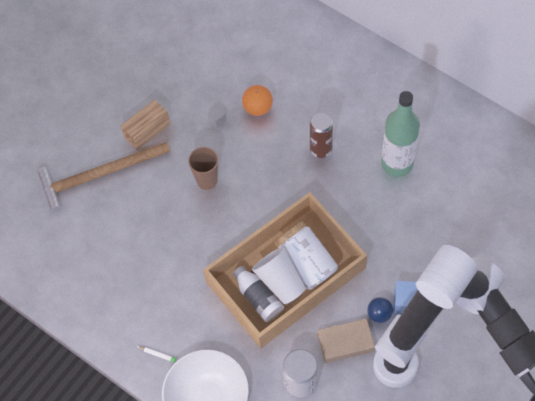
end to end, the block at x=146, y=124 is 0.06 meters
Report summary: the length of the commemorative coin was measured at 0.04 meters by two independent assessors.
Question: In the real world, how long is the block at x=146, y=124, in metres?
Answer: 0.06

